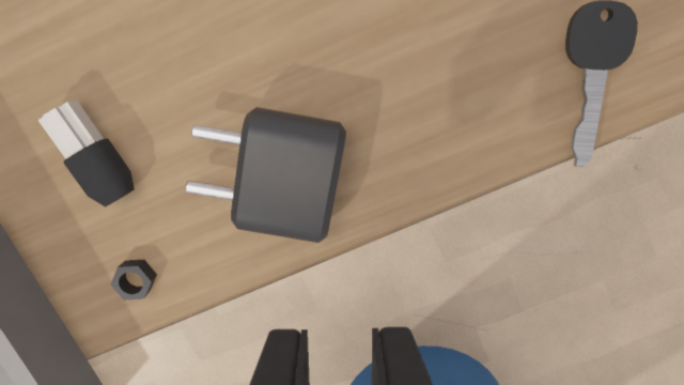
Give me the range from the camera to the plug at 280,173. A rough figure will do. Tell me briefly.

16 cm, roughly.

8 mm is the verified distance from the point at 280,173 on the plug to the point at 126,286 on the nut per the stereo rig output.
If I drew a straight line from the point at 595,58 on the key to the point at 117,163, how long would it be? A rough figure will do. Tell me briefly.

Somewhere around 16 cm.

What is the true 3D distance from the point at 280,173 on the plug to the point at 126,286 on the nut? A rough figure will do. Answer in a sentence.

8 mm can't be right. It looks like about 8 cm.

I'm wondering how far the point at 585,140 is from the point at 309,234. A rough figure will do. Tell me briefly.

About 10 cm, straight-line.

